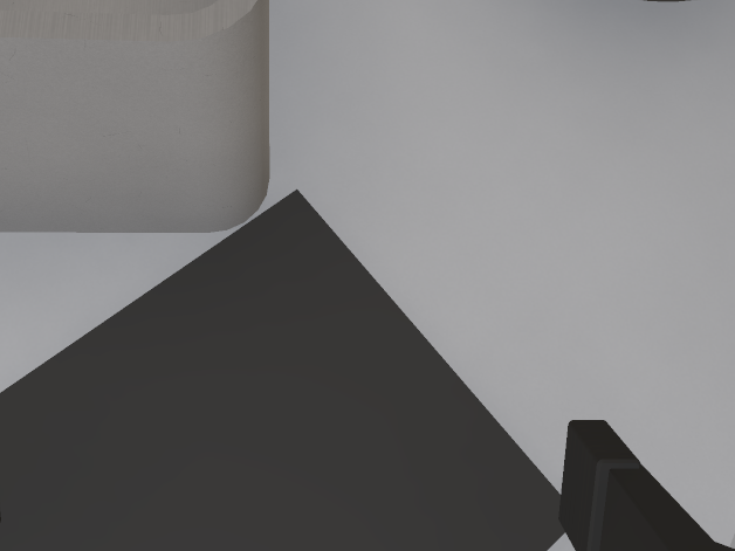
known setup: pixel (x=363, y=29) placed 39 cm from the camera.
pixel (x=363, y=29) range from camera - 39 cm
